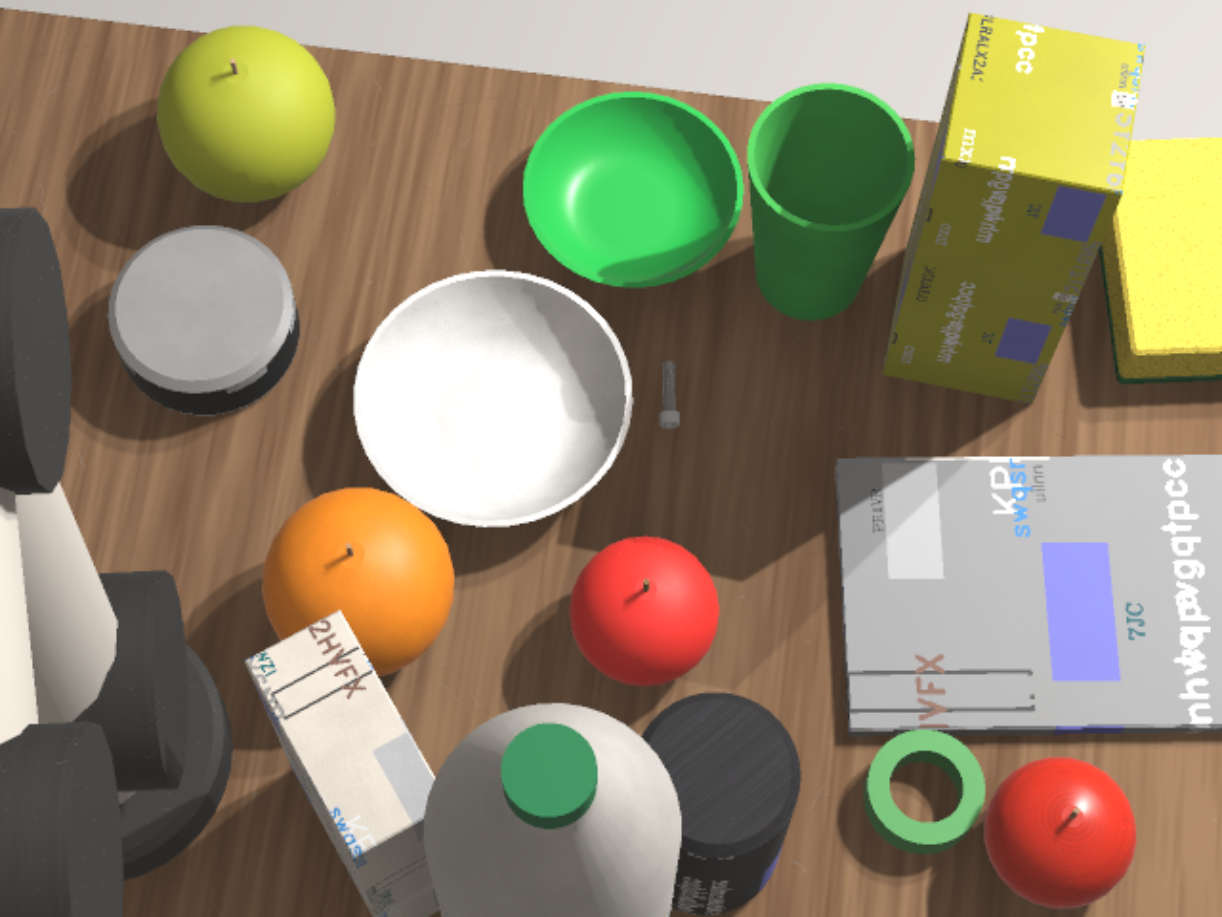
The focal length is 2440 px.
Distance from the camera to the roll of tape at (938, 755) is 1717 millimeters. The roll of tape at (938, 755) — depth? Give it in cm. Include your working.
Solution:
Distance from the camera: about 171.7 cm (as stated)
So the depth is 171.7 cm.
